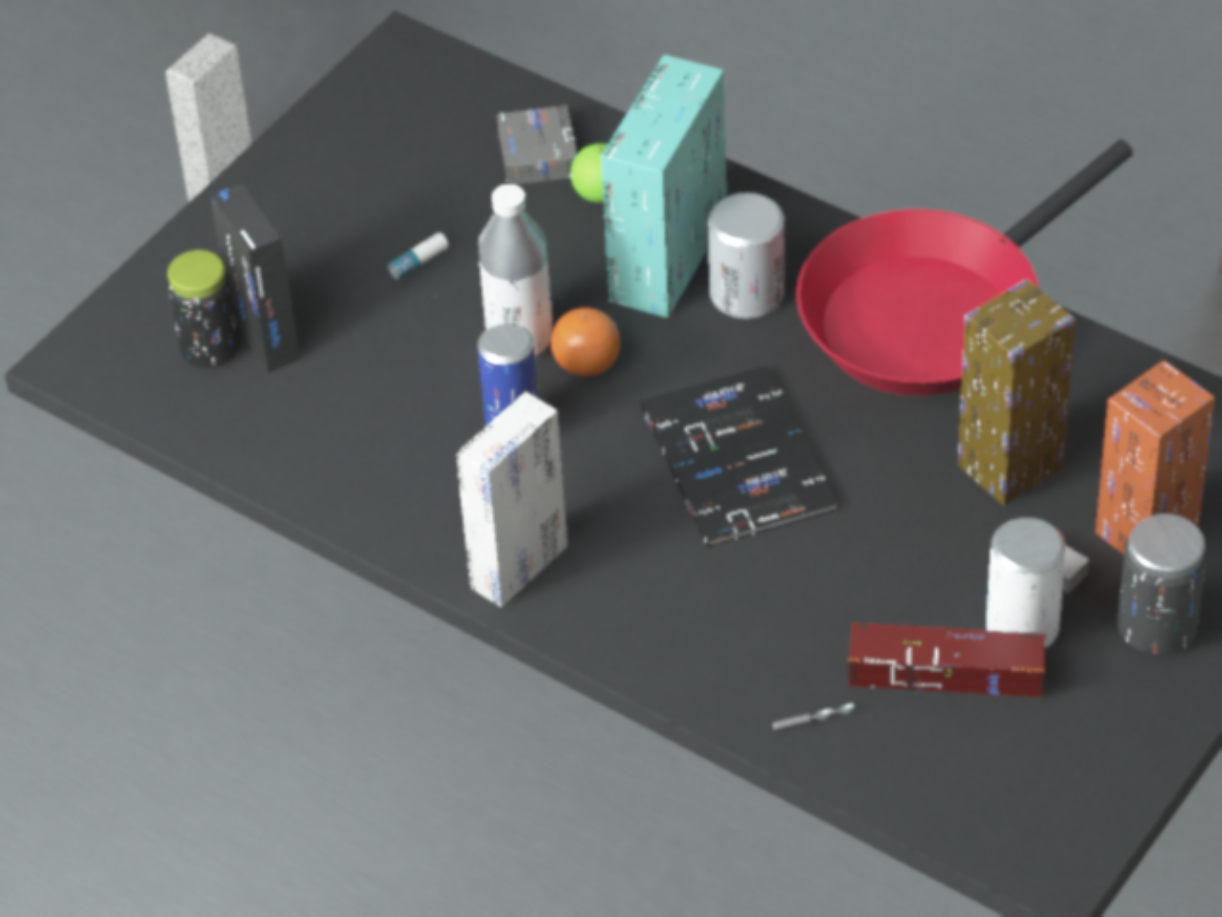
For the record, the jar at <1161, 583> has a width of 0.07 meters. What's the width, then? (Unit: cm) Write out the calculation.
Actual span = 7.0 cm, as given
No estimate is needed, so the answer is 7.0 cm.
